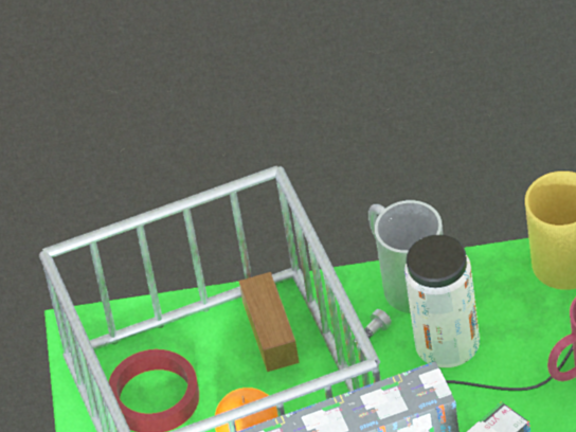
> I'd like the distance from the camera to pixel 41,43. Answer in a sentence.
Seen from the camera, pixel 41,43 lies at a depth of 6.45 meters.
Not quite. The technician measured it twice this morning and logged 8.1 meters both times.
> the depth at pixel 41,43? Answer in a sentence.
Measured from the camera, pixel 41,43 is 8.1 meters away.
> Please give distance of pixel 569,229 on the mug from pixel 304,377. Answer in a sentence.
The 3D distance between pixel 569,229 on the mug and pixel 304,377 comes to 0.41 meters.
